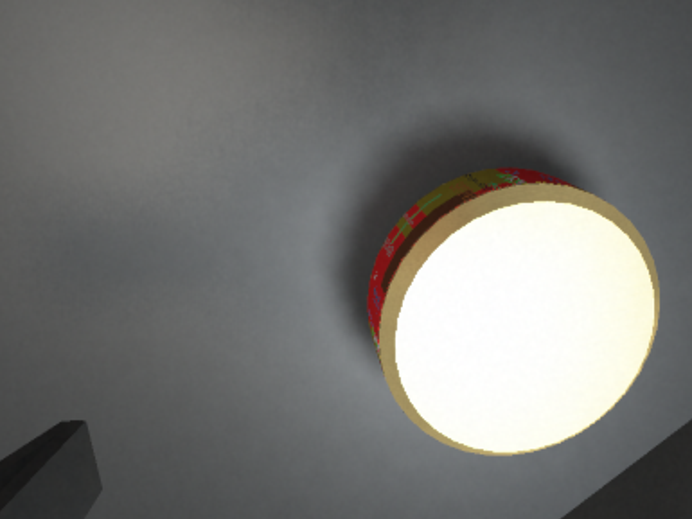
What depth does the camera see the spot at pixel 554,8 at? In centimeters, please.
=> The depth is 18.7 cm.
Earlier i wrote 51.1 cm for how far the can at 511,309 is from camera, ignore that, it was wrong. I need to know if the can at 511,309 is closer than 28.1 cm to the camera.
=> yes
